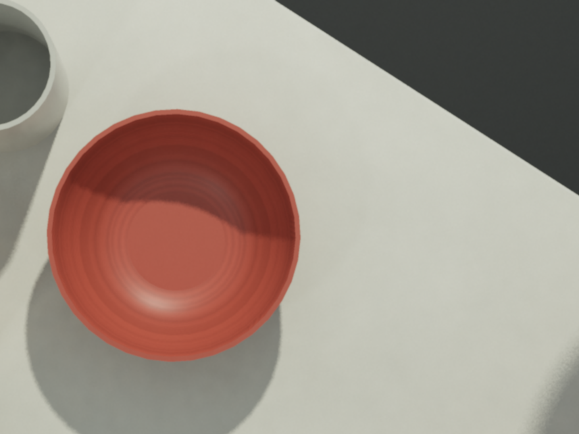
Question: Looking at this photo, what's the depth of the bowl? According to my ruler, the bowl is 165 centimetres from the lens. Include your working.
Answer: Depth ≈ 165.0 cm (your figure)
So the depth is 165.0 cm.
